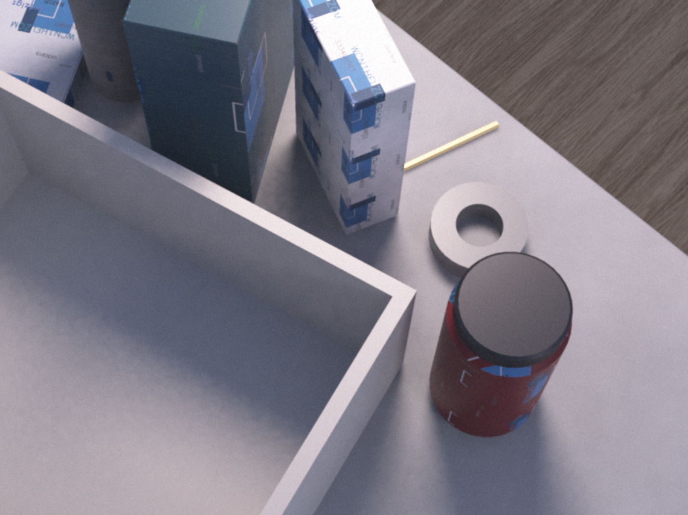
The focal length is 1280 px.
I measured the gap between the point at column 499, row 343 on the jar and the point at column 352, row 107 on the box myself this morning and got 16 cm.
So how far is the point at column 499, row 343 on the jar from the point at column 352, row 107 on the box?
From what you told me, 16 cm.
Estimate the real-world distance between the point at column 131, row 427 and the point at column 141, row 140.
Straight line: 21.7 cm.
